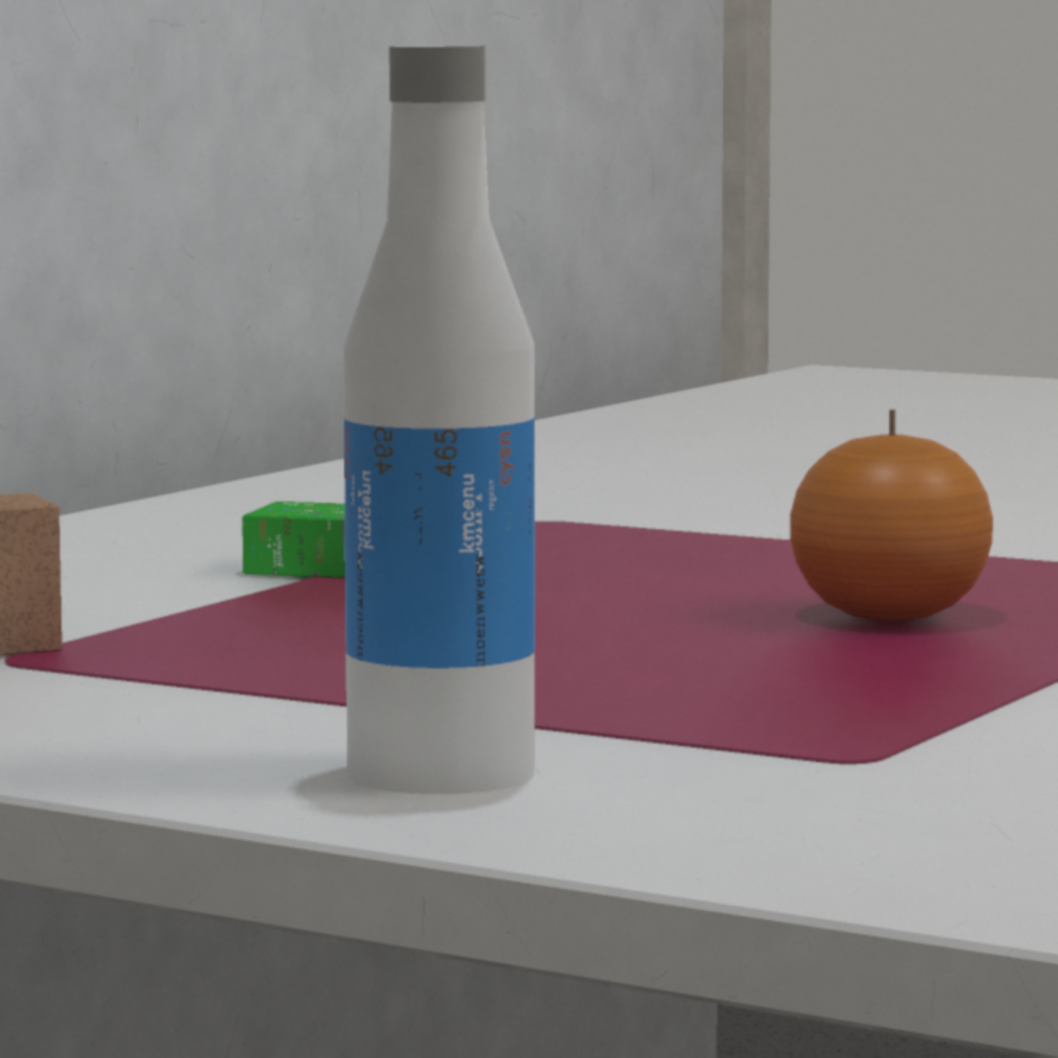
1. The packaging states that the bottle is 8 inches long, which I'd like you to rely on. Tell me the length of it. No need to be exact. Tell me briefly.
It's 8 inches.
